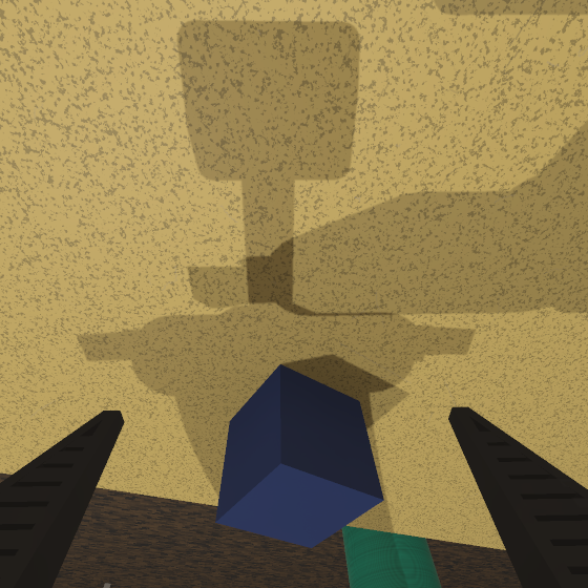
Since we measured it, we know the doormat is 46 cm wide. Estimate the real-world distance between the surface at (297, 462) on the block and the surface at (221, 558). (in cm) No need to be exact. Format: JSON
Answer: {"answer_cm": 208}
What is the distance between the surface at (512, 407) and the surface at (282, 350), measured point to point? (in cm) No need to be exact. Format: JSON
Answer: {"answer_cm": 11}
